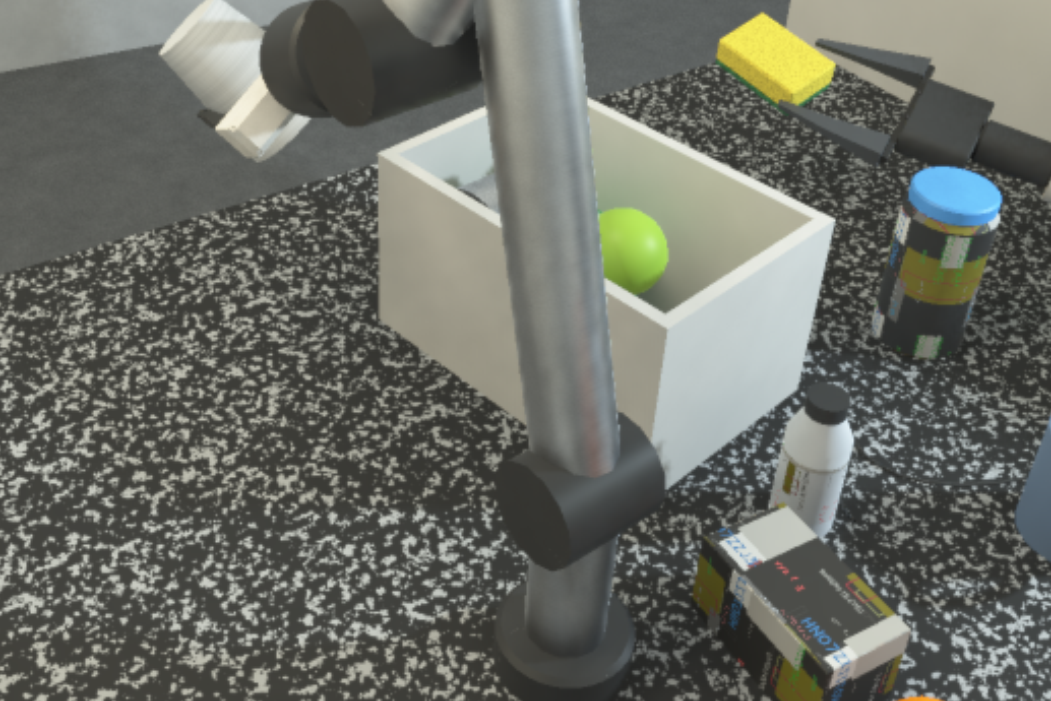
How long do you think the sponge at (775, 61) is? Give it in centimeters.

9.8 centimeters

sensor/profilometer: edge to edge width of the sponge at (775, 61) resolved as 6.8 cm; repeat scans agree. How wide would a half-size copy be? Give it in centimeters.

3.4 centimeters

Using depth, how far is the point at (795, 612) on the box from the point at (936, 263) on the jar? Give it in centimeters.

37.3 centimeters

